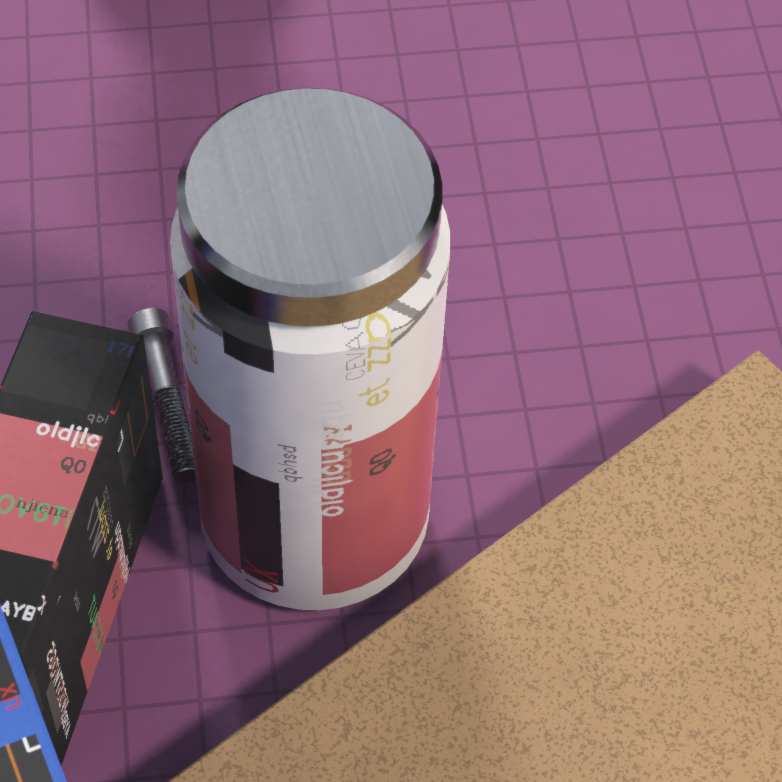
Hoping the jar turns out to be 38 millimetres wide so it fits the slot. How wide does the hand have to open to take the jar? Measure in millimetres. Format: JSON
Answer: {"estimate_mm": 61}
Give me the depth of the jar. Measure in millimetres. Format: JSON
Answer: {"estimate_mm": 447}
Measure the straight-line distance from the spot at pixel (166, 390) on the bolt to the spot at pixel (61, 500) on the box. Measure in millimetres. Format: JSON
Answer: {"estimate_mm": 98}
